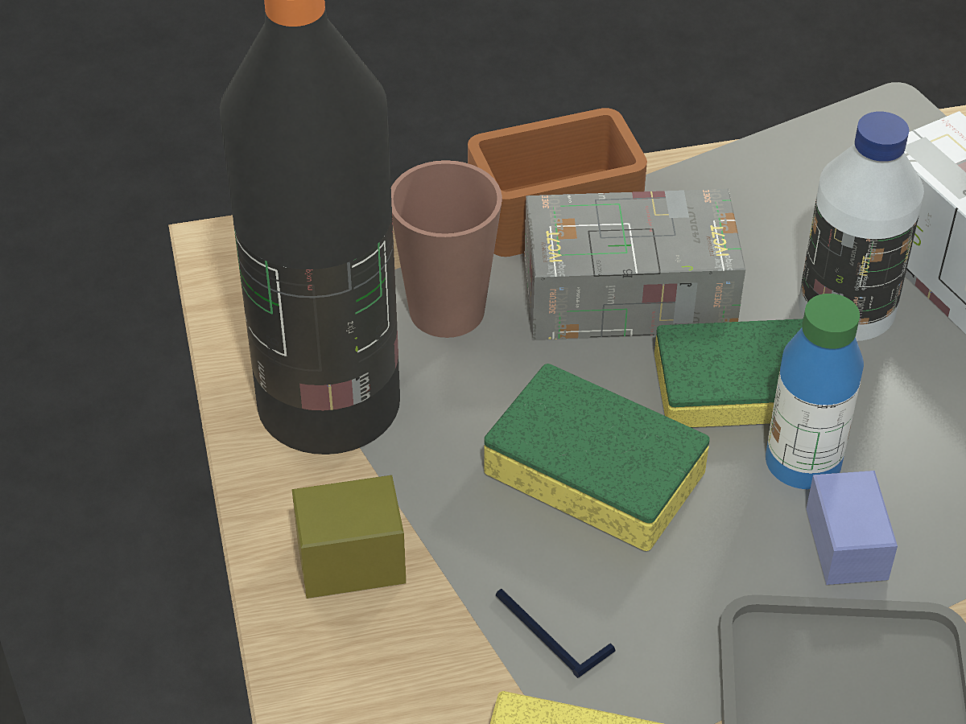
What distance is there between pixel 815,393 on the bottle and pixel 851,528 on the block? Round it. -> 0.08 meters
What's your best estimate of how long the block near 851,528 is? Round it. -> 0.06 meters
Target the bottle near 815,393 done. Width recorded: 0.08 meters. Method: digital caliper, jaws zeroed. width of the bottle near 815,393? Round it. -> 0.08 meters
